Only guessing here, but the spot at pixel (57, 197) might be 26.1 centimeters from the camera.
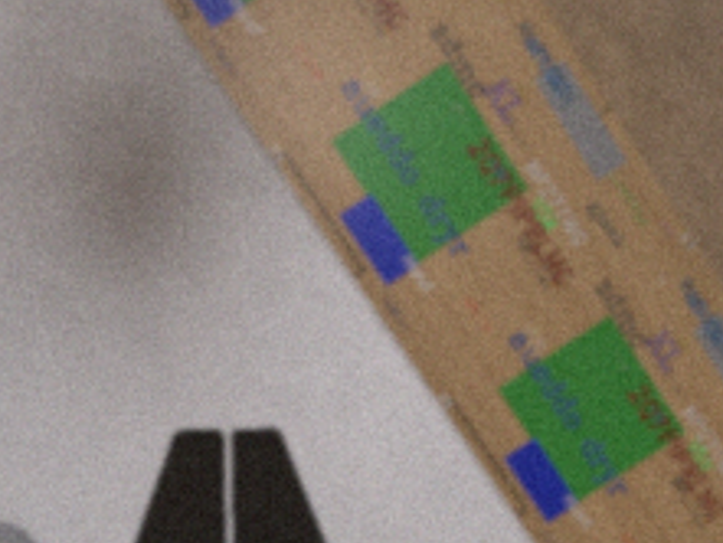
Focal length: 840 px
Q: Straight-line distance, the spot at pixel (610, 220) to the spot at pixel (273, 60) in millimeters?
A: I'd say 413 mm.
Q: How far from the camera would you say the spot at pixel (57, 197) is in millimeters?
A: Somewhere near 273 mm.
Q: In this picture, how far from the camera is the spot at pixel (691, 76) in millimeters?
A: Roughly 759 mm.
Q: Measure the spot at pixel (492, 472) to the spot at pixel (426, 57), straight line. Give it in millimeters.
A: Roughly 479 mm in a straight line.
